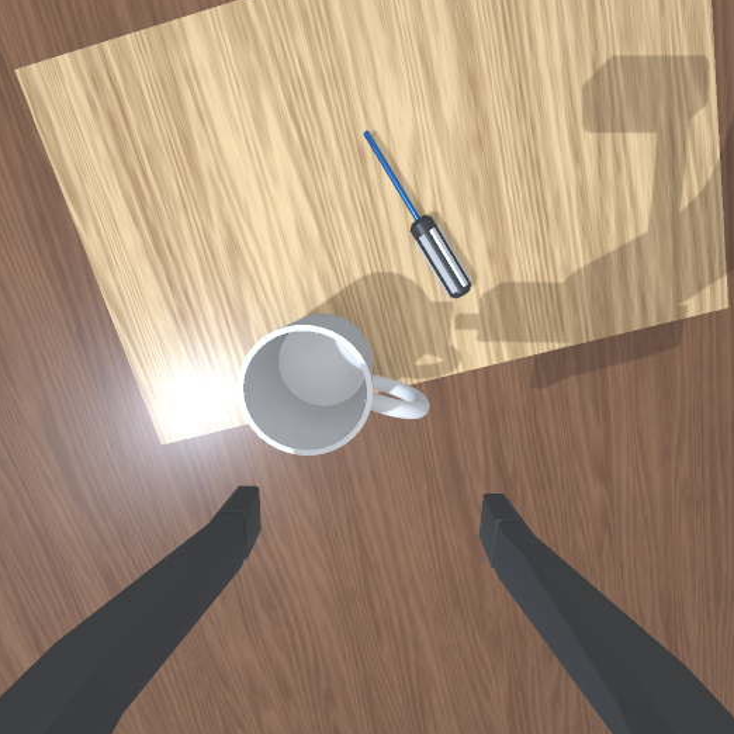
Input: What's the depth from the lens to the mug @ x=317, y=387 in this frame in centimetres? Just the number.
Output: 26.6
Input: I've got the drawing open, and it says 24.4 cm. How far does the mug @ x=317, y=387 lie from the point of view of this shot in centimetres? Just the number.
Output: 24.4
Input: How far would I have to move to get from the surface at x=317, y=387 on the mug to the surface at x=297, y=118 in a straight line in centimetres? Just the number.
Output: 15.9
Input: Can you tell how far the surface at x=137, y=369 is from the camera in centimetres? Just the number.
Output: 24.6
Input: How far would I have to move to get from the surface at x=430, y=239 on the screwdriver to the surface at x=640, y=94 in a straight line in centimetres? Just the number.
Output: 14.3
